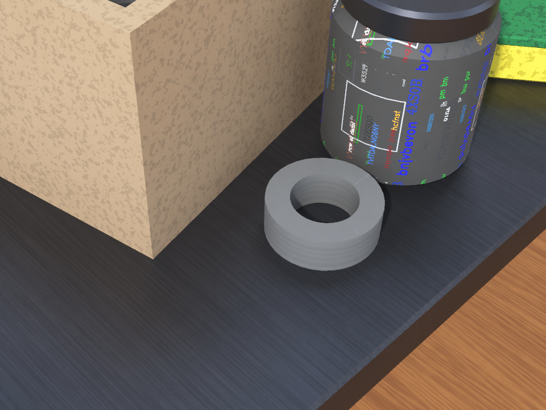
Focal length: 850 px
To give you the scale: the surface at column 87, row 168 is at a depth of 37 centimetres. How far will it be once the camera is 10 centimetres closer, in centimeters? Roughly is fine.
27 centimetres
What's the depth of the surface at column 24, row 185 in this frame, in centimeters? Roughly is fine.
about 41 centimetres
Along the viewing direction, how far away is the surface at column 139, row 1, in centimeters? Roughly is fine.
about 31 centimetres
